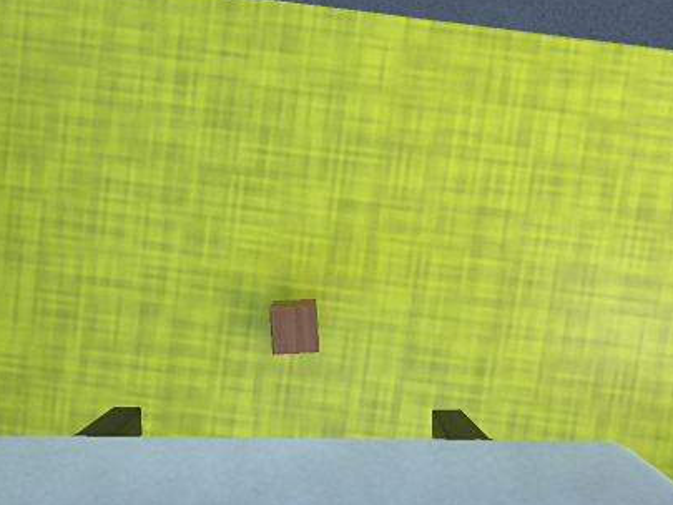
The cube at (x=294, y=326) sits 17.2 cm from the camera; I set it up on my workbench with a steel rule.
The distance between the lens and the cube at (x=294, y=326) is 17.2 cm.
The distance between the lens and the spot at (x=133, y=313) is 18.6 cm.
